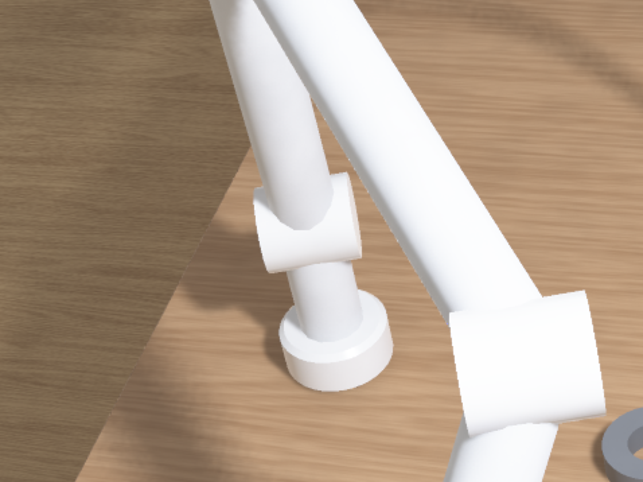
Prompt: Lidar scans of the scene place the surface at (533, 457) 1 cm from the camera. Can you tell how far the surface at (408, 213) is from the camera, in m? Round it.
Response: I'd estimate 1.06 m.

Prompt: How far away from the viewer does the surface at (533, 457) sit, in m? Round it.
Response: About 1.02 m, going by the photo. Is 1 cm a typo?

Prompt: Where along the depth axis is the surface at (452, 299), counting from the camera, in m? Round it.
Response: It's 1.03 m away.

